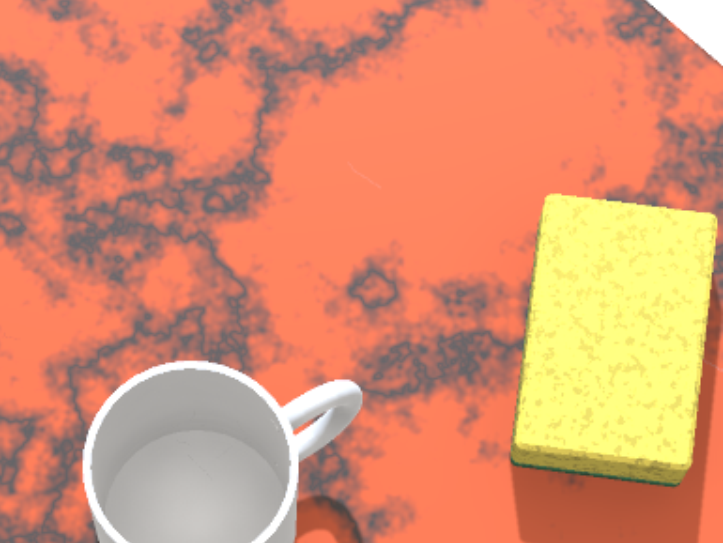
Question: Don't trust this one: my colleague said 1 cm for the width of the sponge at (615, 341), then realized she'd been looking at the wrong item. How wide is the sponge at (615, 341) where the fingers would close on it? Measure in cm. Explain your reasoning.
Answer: Distance from the camera ~ 122.2 cm
Opposite edges: (527, 330), (704, 351)
Apparent size = sqrt((704 - 527)**2 + (351 - 330)**2) = 178 px
Focal length ~ 3020 px
Physical size = distance from the camera * apparent size / focal length = 122.2 * 178 / 3020 = 7.2 cm
